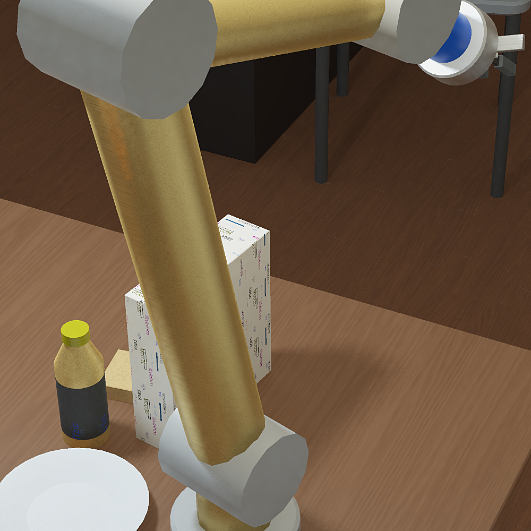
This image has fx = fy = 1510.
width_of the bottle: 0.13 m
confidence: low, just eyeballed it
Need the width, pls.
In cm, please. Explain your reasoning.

Depth ≈ 163.5 cm
Edges: (56, 387), (105, 382)
Apparent size = √((105 − 56)² + (387 − 382)²) = 49 px
True size = depth × apparent size ÷ focal length = 163.5 × 49 ÷ 1510 = 5.3 cm
